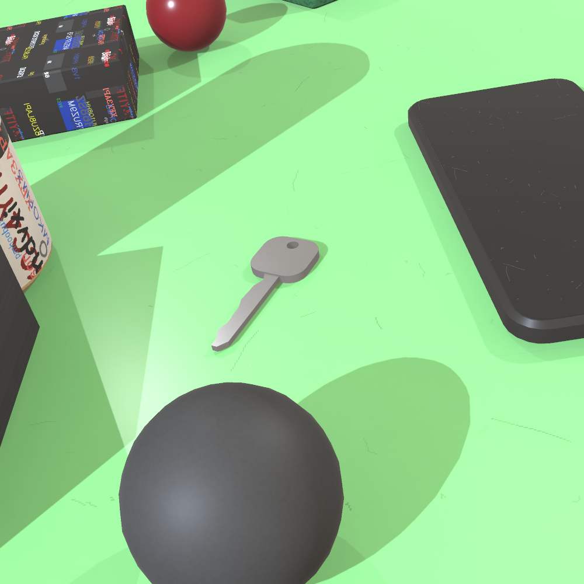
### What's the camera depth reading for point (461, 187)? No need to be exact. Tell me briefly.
About 0.24 m from the camera.

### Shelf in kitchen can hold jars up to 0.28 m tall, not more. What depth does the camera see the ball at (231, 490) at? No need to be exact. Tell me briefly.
Approximately 0.12 m.

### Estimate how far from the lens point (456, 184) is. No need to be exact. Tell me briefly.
0.24 m from the camera.

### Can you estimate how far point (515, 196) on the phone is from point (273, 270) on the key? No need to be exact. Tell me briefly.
Roughly 0.08 m in a straight line.

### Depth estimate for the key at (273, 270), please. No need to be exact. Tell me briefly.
Around 0.22 m.

